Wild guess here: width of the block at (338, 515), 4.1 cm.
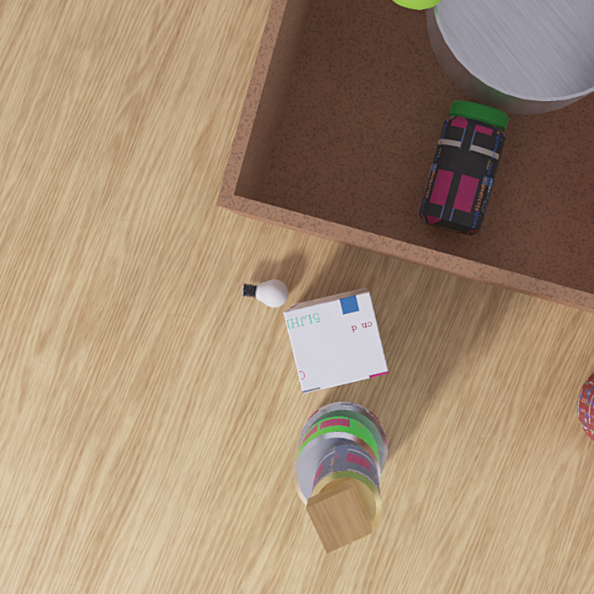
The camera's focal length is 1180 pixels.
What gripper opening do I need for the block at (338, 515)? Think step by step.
Distance from the camera ≈ 82.9 cm
Endpoints: (315, 527), (363, 505)
Apparent span = √((363 − 315)² + (527 − 505)²) = 53 px
True span = distance from the camera × apparent span ÷ focal length = 82.9 × 53 ÷ 1180 = 3.7 cm
